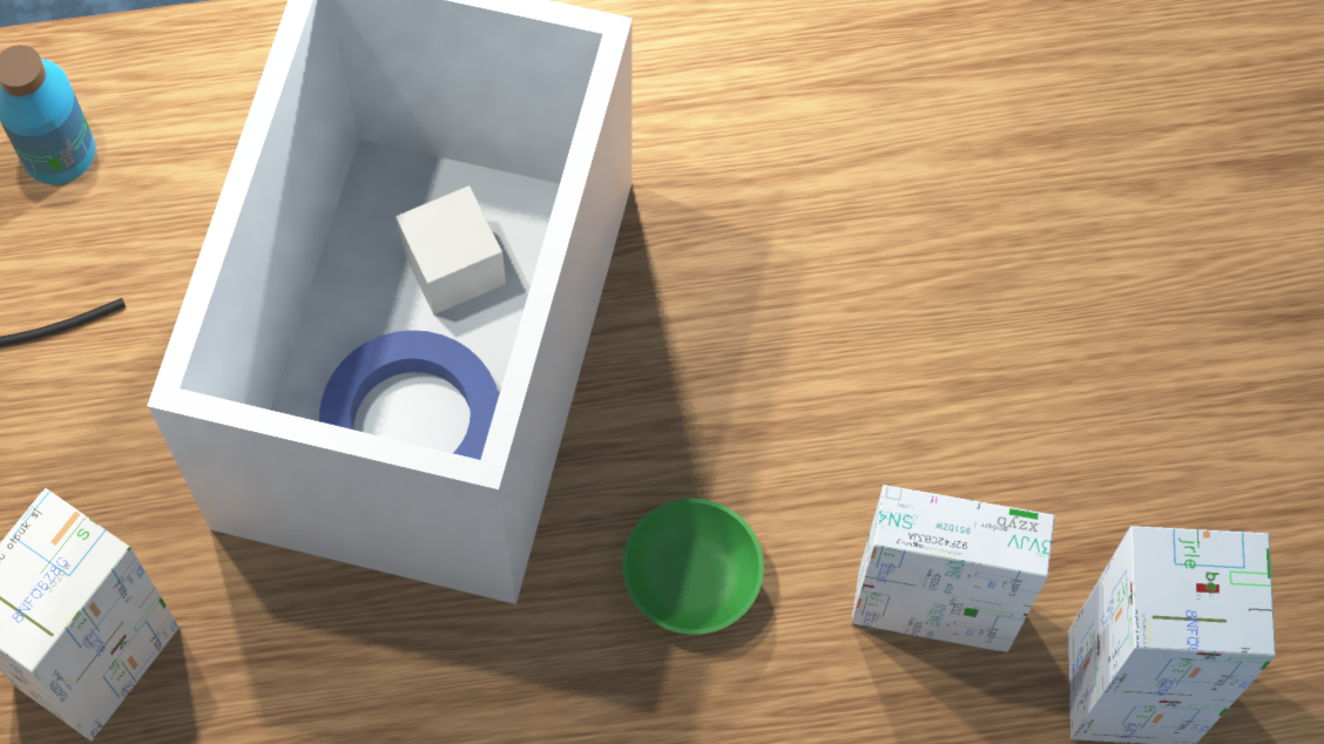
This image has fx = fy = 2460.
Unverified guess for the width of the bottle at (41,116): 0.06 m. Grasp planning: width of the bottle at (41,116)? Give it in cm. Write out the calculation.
Depth ≈ 158.5 cm
Endpoints: (5, 130), (75, 98)
Apparent size = sqrt((75 - 5)^2 + (130 - 98)^2) = 77 px
True size = depth * apparent size / focal length = 158.5 * 77 / 2460 = 5.0 cm
